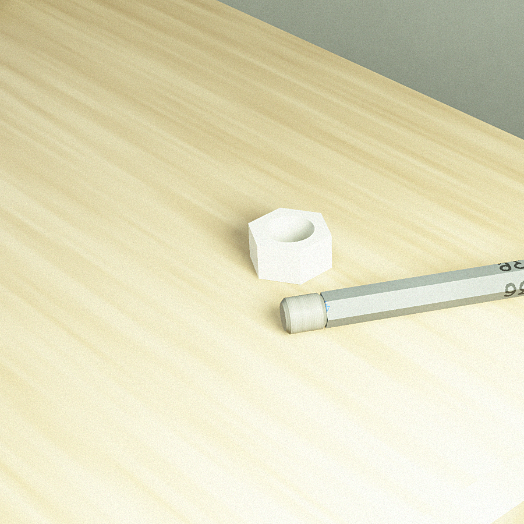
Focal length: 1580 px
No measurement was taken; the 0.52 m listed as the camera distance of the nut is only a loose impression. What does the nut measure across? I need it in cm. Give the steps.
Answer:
Distance ≈ 40.0 cm
Edges: (250, 248), (331, 244)
Span in pixels = √((331 - 250)² + (248 - 244)²) = 81 px
Real span = distance · span in pixels / focal length = 40.0 · 81 / 1580 = 2.1 cm
